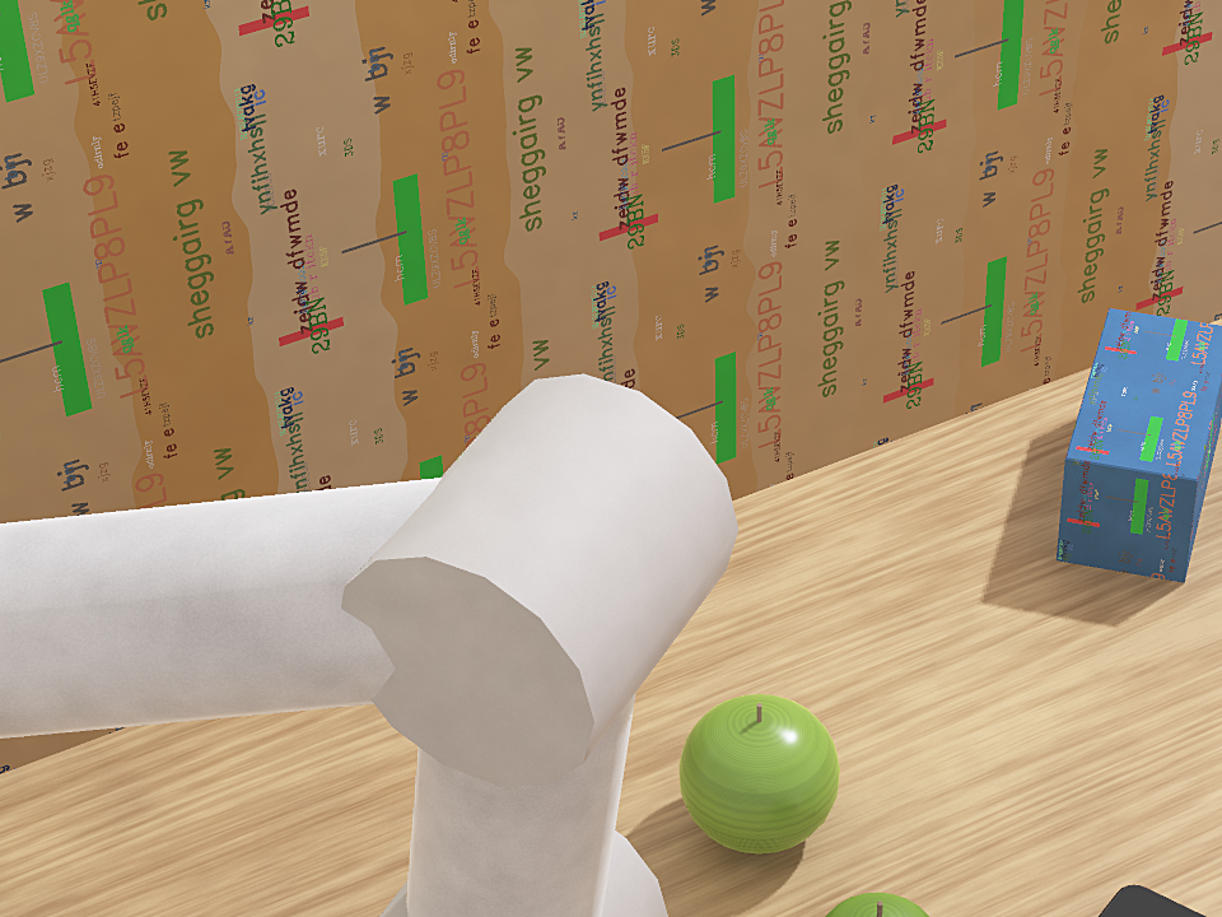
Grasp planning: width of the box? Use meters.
About 0.07 meters across.
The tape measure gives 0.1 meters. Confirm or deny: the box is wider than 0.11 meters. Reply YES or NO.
NO
